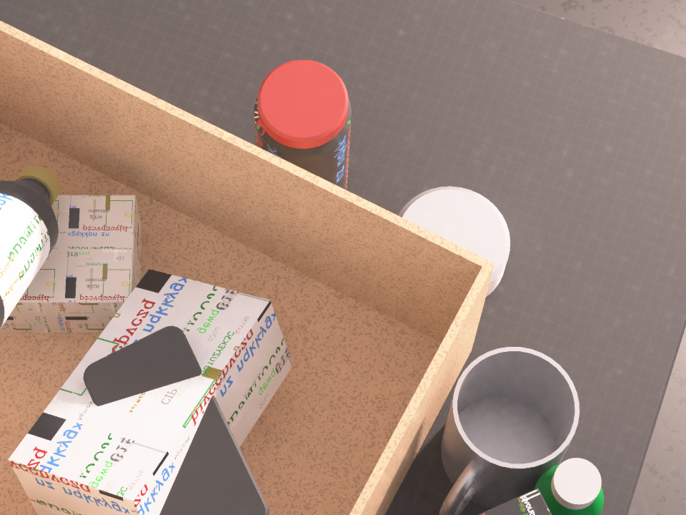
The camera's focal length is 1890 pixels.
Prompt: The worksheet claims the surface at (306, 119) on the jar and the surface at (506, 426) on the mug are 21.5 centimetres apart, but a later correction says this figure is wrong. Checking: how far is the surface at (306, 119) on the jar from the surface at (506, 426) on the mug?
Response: 26.3 centimetres.

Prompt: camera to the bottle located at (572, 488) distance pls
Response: 118.2 centimetres.

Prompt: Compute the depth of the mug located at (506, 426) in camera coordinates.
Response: 132.8 centimetres.

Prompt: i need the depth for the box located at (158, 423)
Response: 119.8 centimetres.

